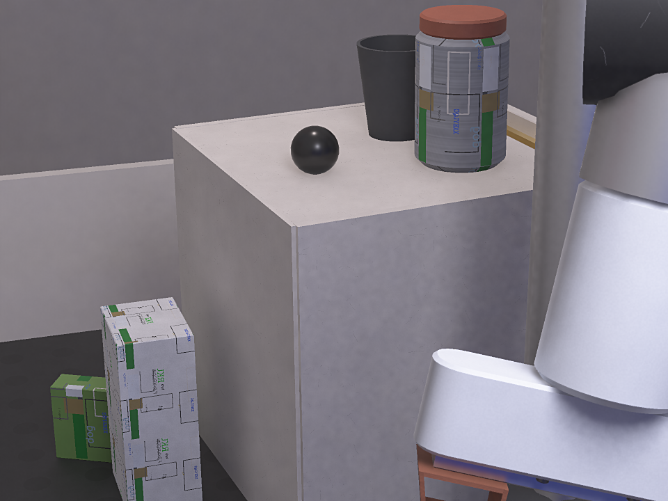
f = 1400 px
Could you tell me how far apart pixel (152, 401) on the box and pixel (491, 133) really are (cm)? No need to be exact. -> 36 centimeters.
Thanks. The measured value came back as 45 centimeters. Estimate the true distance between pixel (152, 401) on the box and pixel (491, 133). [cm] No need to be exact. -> 45 centimeters.
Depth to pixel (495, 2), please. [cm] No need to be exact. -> 534 centimeters.
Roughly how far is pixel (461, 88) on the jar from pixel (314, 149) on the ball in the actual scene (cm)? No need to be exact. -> 16 centimeters.
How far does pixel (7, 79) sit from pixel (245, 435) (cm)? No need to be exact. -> 309 centimeters.
